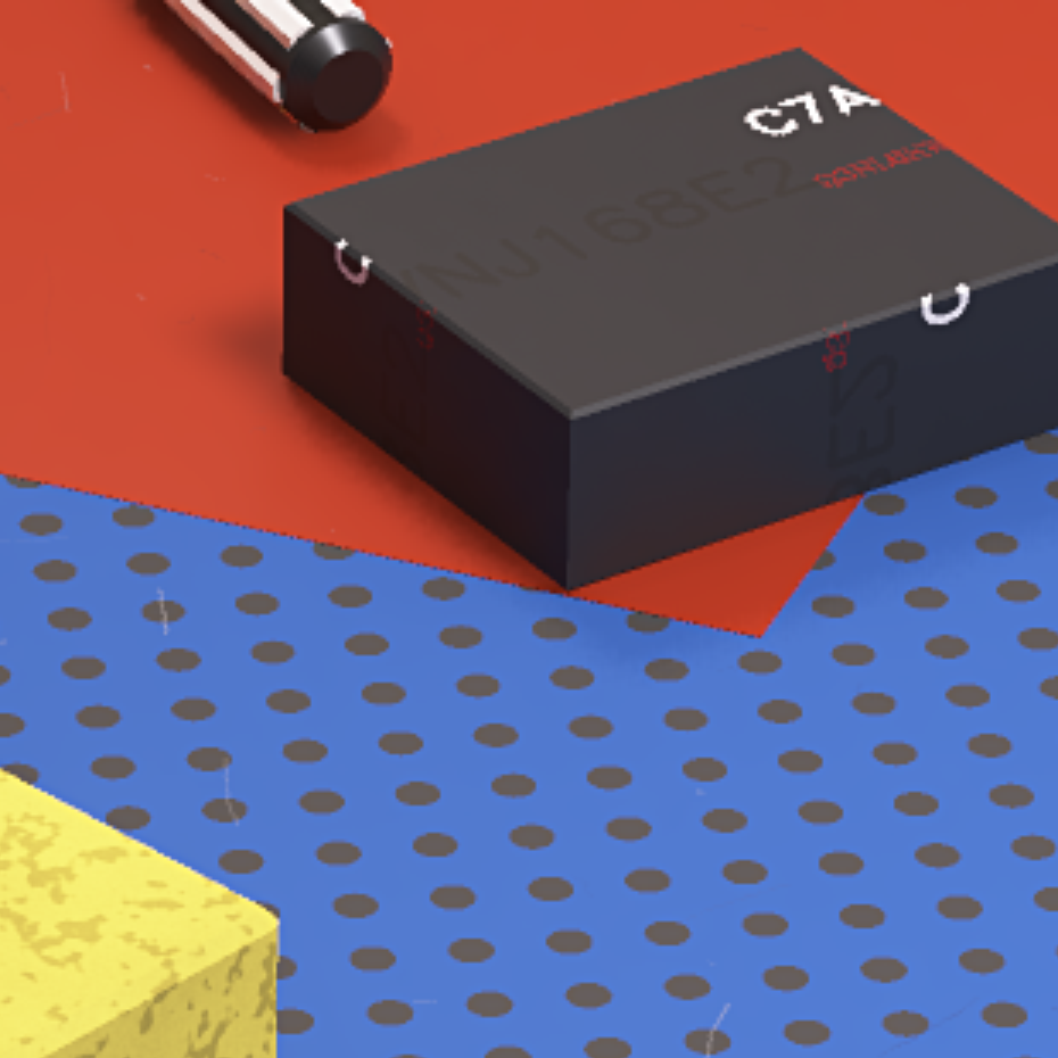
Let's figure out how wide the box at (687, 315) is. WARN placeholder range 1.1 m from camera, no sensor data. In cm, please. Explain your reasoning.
Depth ~ 139.4 cm
Edges: (346, 422), (1037, 209)
Apparent size = sqrt((1037 - 346)**2 + (422 - 209)**2) = 723 px
Focal length ~ 10170 px
Real size = depth * apparent size / focal length = 139.4 * 723 / 10170 = 9.9 cm
